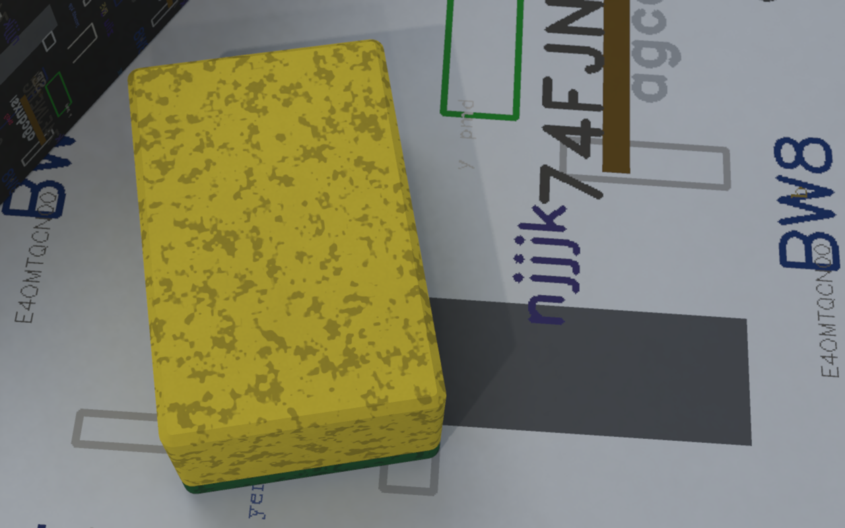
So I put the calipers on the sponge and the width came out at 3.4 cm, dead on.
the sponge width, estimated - 3.4 cm
